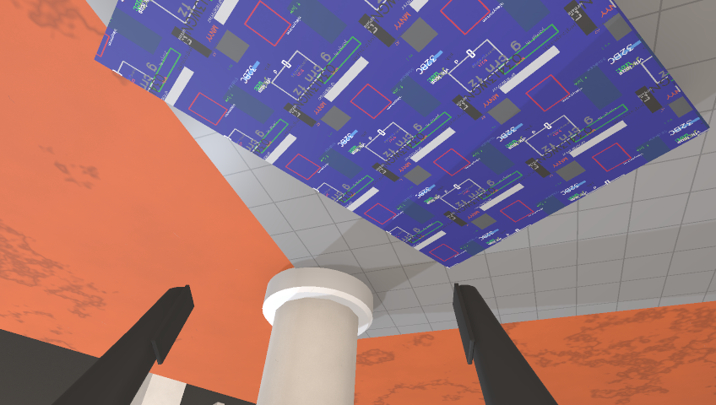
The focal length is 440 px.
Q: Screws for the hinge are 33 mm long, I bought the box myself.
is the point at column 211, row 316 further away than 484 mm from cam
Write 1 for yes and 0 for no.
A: 0
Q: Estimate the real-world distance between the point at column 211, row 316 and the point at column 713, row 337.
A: 450 mm
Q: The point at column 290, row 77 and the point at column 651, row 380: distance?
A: 497 mm
